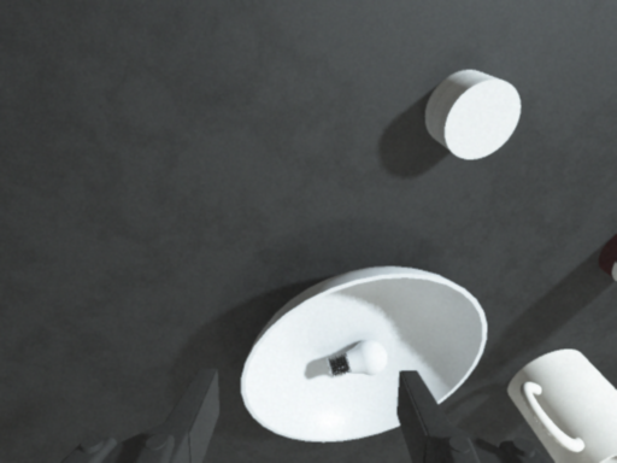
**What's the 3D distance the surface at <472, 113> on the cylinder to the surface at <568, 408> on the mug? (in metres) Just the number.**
0.323

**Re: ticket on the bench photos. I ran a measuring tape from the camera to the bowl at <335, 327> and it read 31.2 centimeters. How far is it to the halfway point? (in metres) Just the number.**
0.156

